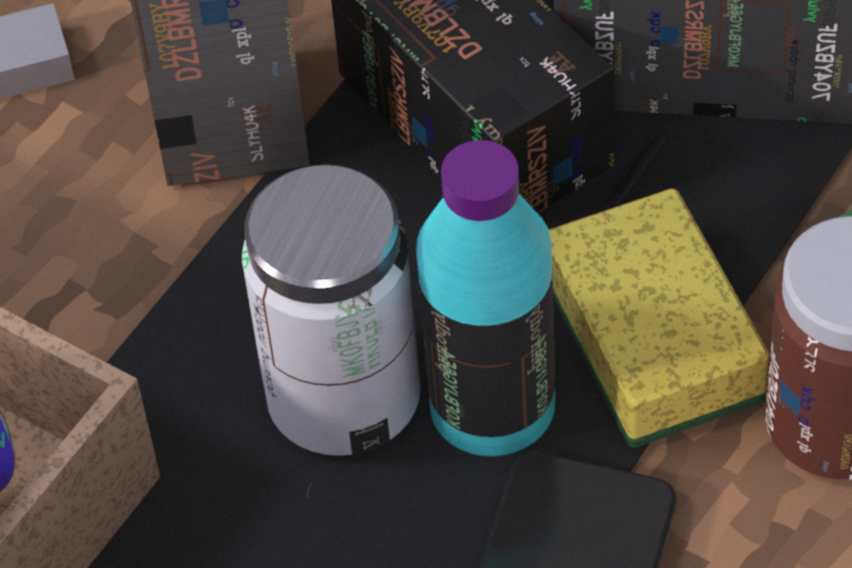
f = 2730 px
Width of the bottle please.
Around 0.05 m.
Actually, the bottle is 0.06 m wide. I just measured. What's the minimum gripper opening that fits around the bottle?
0.06 m.
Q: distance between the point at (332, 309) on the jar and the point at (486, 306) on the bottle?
Around 0.07 m.
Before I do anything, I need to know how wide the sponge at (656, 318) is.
Around 0.08 m.
